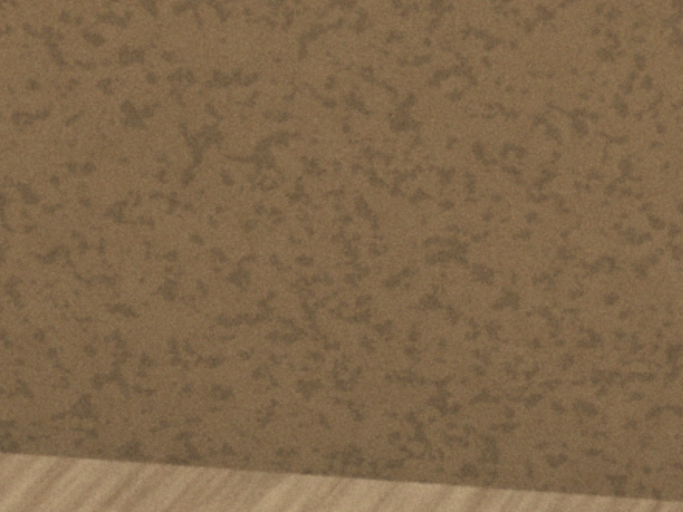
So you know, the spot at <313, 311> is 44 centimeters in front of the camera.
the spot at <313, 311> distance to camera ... 44 centimeters
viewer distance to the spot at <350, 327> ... 44.2 centimeters
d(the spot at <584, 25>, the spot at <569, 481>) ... 9.1 centimeters
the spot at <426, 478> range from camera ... 45.8 centimeters
